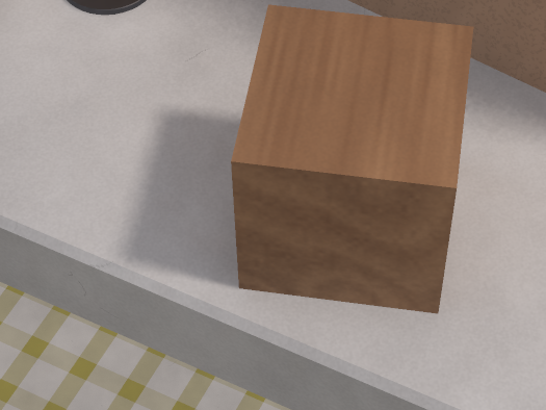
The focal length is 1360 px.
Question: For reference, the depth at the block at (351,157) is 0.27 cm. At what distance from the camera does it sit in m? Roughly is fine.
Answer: I think there's been a mix-up: it looks like 0.27 m, not 0.27 cm.

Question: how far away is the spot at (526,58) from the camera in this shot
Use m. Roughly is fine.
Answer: The camera is 0.34 m from the spot at (526,58).

